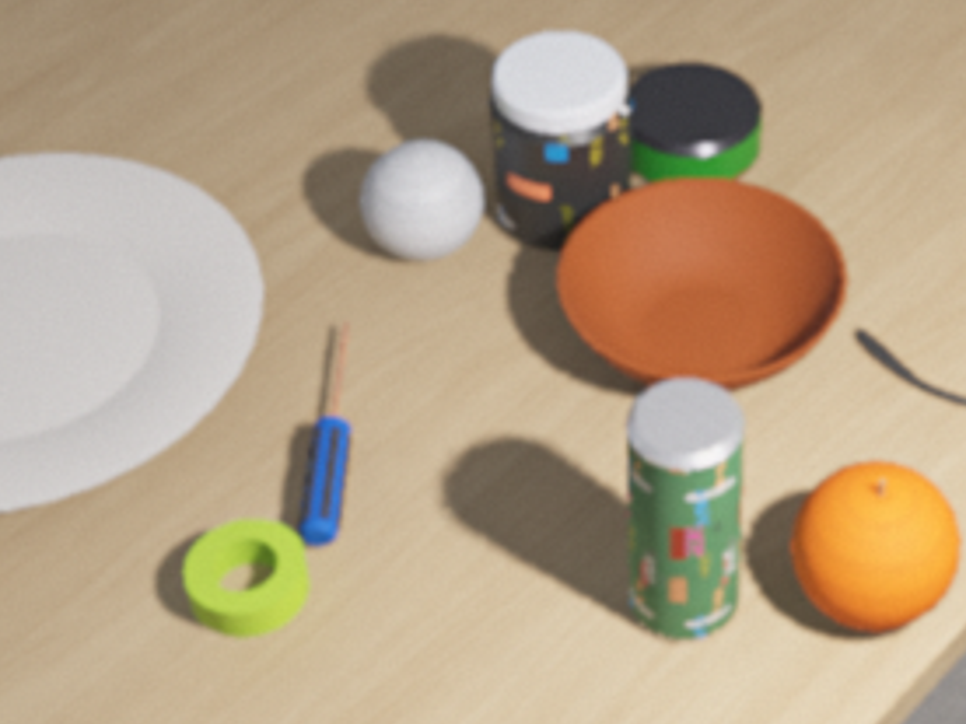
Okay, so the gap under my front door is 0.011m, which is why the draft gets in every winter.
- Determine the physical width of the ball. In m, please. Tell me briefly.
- Looks like 0.06 metres.
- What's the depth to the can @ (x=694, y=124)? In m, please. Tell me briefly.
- Maybe 1.29 metres.
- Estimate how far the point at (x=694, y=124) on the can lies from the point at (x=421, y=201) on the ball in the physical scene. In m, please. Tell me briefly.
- 0.17 metres or so.
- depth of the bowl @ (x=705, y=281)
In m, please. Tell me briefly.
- Around 1.24 metres.
